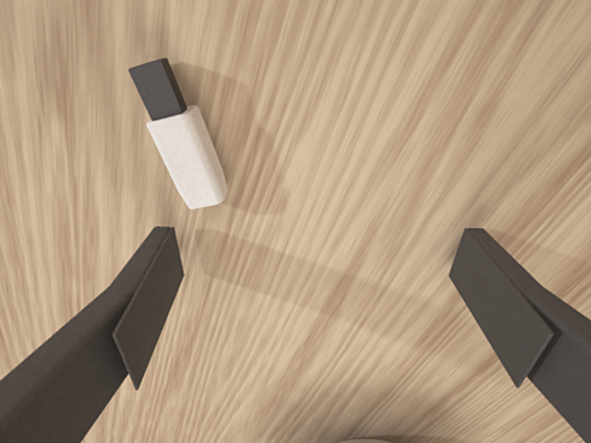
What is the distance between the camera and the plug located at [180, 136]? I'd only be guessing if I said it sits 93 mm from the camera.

81 mm.

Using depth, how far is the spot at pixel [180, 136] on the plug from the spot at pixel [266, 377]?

119 mm.

